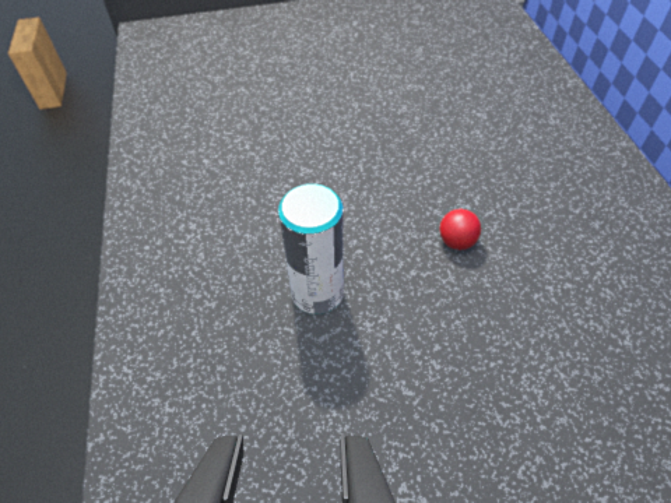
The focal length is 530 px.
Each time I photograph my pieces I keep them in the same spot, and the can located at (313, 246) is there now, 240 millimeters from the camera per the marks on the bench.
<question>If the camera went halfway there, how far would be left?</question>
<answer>120 millimeters</answer>
